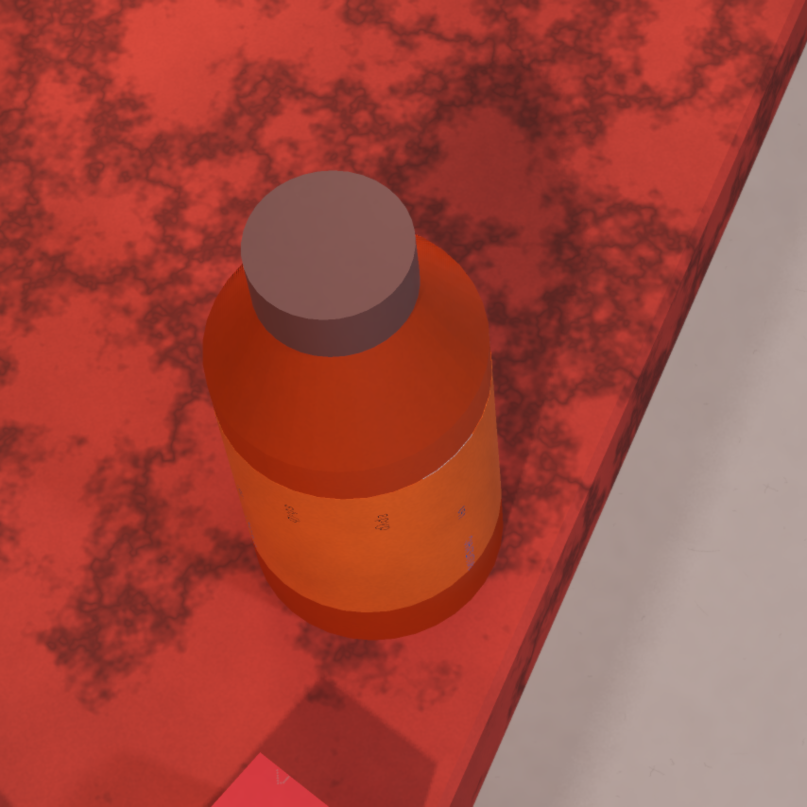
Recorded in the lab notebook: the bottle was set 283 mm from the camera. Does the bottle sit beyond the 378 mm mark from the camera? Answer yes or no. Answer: no
